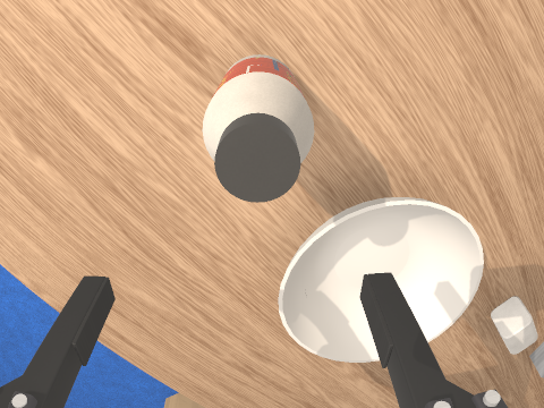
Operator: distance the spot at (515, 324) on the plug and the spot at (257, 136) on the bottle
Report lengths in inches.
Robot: Around 13.6 in
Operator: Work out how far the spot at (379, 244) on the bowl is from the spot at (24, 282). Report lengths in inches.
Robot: Around 13.4 in
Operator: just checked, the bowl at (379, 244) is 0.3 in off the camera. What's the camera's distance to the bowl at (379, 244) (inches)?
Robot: Roughly 11.5 in. The 0.3 in figure must have the wrong number or unit.
